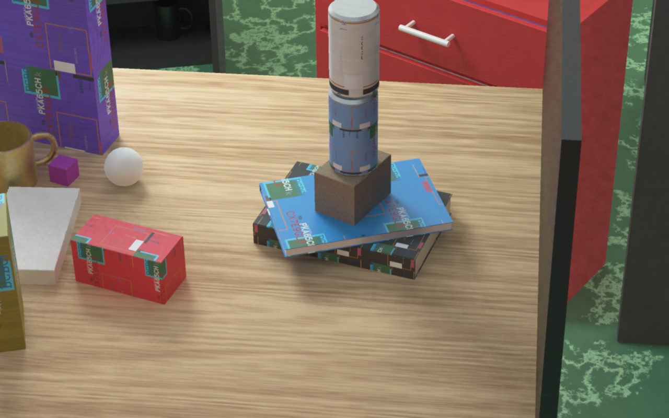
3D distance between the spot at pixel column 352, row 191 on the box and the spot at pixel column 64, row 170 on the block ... 0.46 metres
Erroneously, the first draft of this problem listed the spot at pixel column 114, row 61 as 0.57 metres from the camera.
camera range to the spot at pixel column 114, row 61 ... 4.12 metres
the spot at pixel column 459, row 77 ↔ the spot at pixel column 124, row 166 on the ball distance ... 0.91 metres
